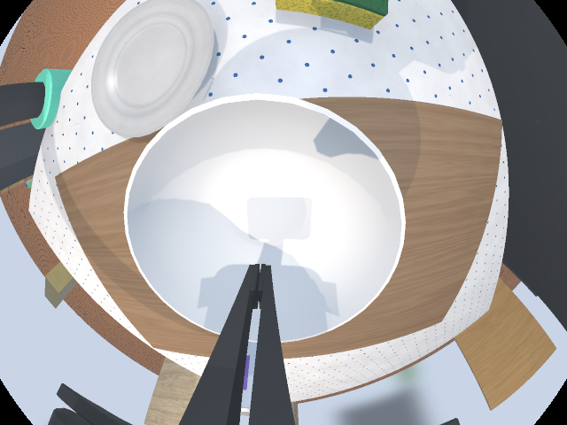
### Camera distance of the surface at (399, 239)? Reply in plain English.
11.6 centimeters from the camera.

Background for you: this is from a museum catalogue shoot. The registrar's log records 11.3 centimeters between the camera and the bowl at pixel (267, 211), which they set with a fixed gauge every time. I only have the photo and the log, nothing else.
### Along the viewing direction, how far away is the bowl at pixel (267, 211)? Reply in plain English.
The depth is 11.3 centimeters.

